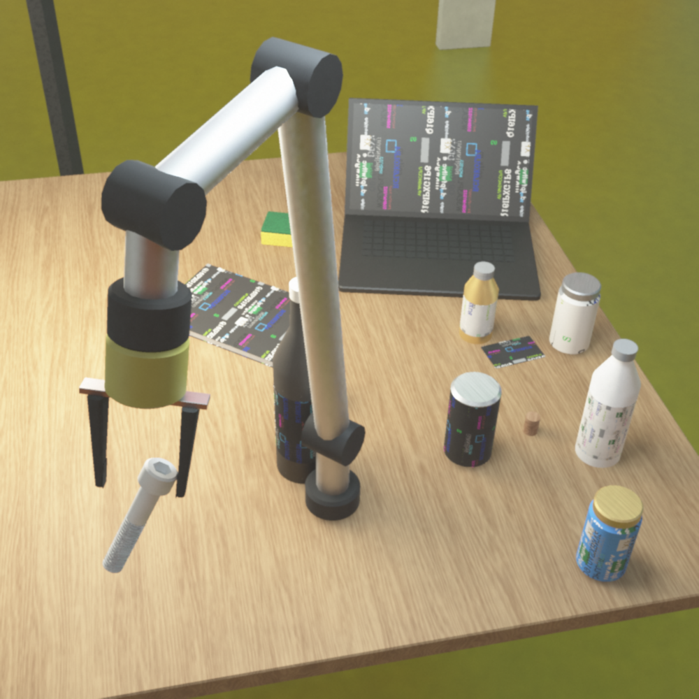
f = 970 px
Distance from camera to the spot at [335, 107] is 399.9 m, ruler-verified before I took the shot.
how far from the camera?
It looks closer to 399.9 cm, so I'd double-check that 399.9 m.

